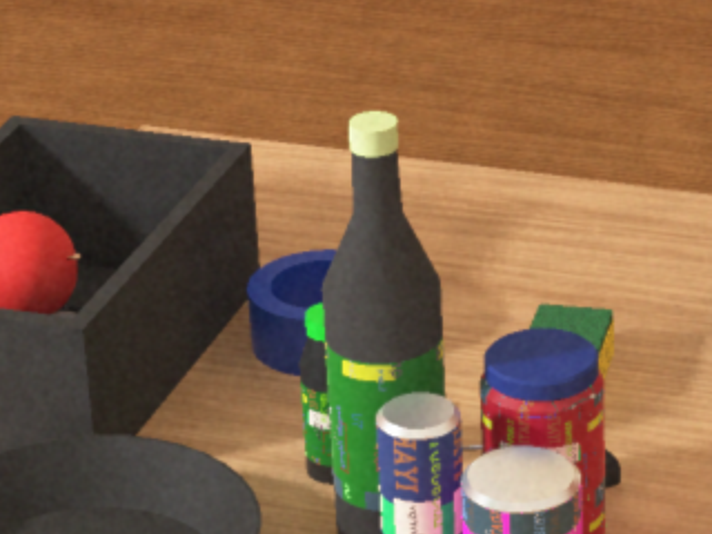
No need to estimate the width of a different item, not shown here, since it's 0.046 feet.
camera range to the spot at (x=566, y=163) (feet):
13.7
